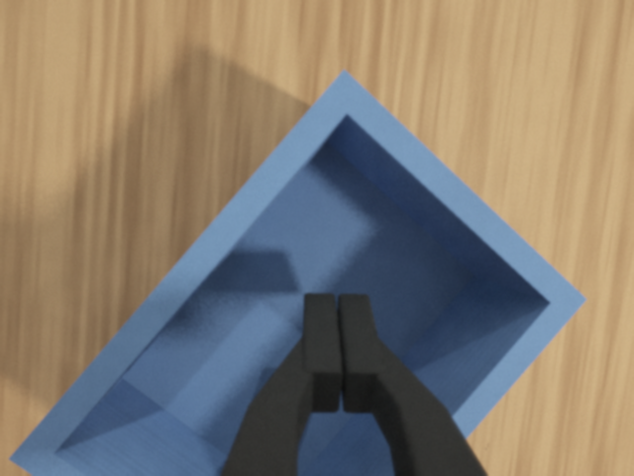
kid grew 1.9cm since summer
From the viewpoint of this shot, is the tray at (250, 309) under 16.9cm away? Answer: yes
